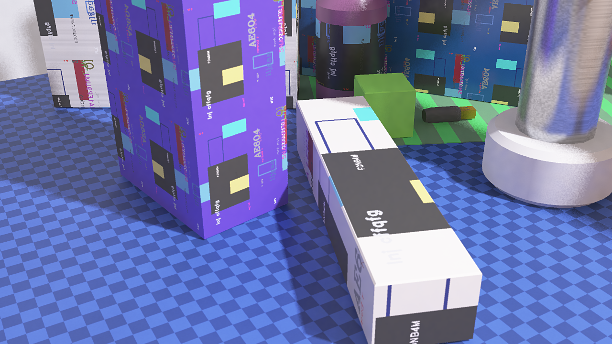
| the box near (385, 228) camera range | 30.5 cm |
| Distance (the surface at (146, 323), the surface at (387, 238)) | 11.6 cm |
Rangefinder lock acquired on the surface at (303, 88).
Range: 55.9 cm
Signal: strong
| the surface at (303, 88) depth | 55.9 cm |
